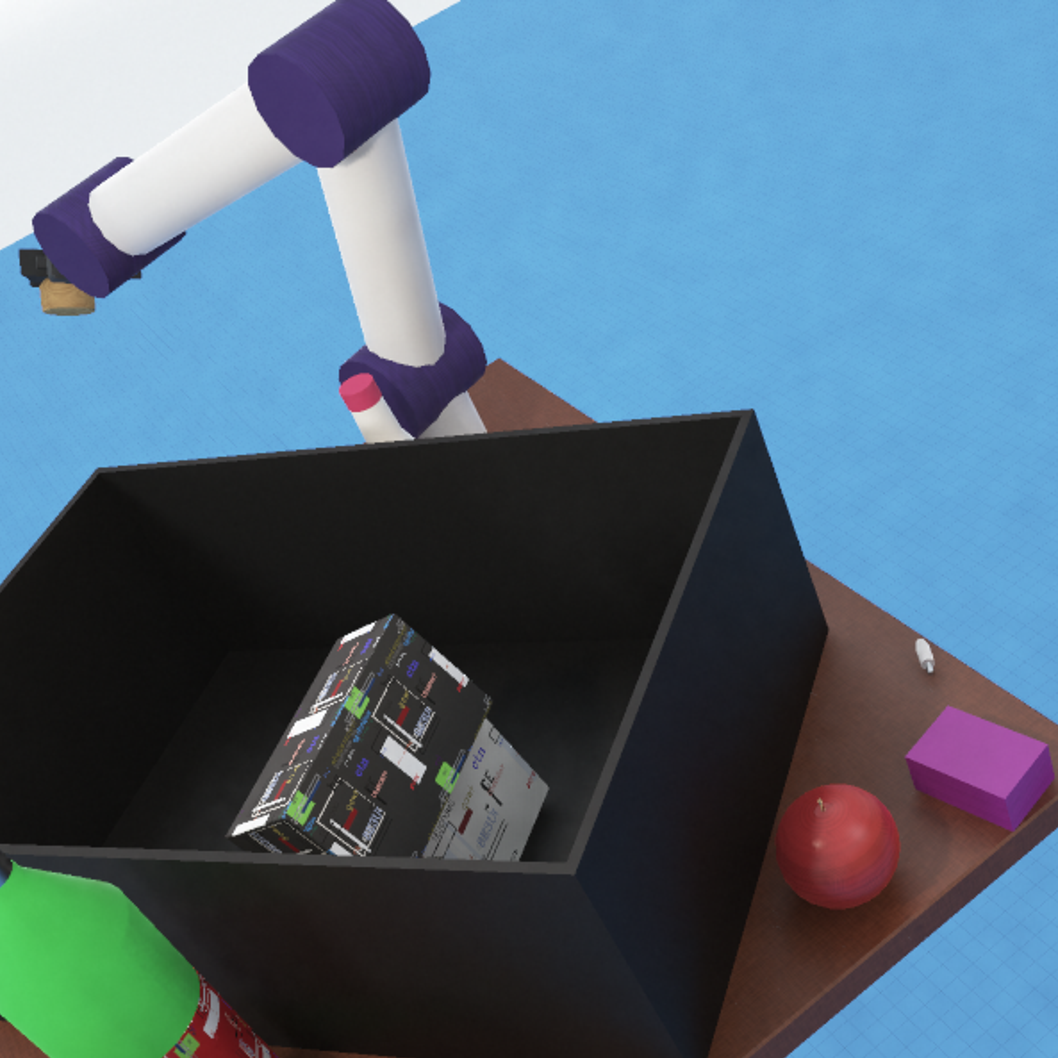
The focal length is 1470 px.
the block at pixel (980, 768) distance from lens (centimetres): 98
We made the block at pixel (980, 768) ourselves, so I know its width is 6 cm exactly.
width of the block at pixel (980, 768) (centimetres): 6
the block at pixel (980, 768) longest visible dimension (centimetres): 9
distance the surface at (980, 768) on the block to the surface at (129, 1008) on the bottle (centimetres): 53
